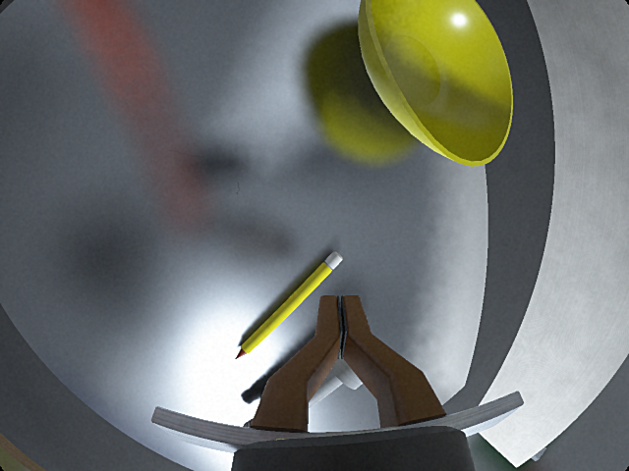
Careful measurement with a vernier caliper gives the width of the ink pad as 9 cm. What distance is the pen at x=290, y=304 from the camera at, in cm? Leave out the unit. 13.8
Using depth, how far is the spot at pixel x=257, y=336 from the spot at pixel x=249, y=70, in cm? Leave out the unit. 14.9
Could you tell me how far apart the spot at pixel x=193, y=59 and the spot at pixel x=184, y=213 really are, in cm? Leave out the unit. 8
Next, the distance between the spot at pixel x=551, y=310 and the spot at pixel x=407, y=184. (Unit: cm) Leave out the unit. 51.1
